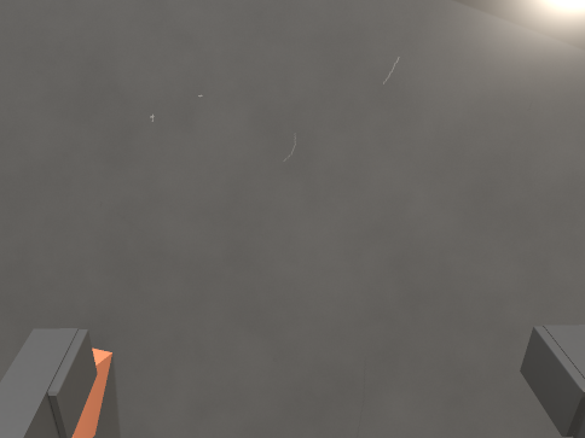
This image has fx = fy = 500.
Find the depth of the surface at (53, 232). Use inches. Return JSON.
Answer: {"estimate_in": 11.4}
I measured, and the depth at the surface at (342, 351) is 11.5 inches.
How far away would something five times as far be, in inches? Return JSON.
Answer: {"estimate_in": 57.5}
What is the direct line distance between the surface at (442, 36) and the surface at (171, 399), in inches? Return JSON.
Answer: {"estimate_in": 10.4}
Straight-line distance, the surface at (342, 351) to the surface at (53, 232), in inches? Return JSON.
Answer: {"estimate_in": 7.2}
